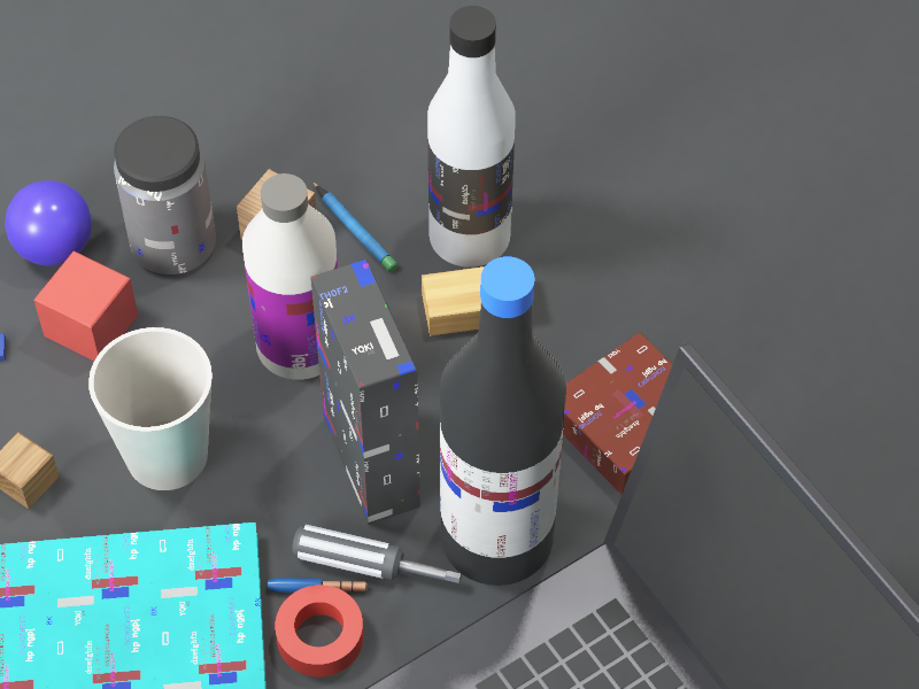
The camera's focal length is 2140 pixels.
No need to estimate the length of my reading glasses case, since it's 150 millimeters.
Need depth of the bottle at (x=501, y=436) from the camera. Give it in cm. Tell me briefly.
Roughly 126 cm.
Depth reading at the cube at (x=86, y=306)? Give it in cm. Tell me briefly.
Approximately 148 cm.
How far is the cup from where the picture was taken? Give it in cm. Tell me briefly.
It's 146 cm away.
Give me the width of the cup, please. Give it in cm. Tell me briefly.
That'd be about 8 cm.
